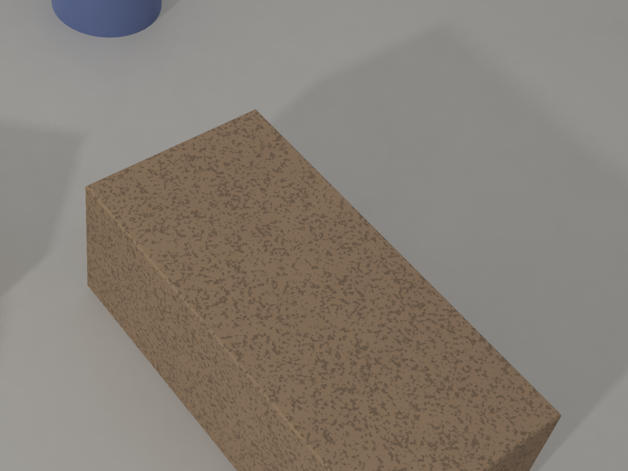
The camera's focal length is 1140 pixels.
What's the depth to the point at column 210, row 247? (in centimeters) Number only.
44.4

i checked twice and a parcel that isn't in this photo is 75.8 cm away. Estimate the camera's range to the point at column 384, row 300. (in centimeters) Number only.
44

